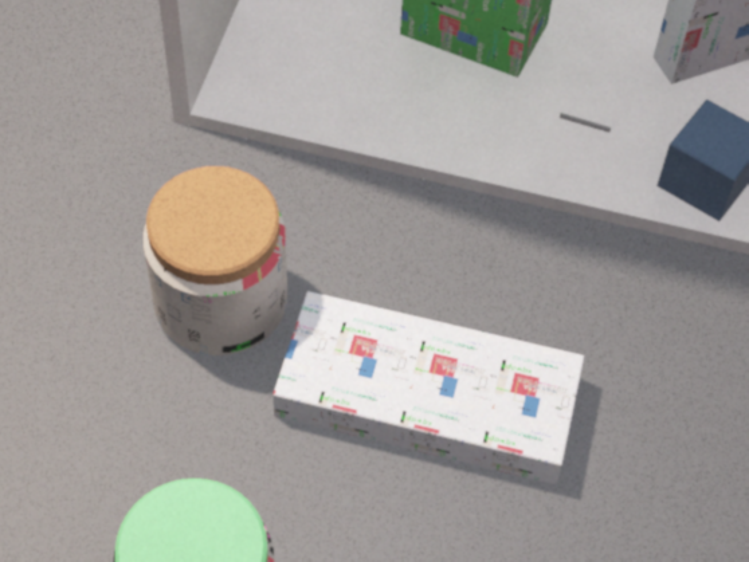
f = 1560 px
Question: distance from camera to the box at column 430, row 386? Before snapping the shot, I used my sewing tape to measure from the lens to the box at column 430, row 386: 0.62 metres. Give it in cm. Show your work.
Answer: Distance from the camera = 62.0 cm, as given
There's nothing to calculate: the depth is 62.0 cm.
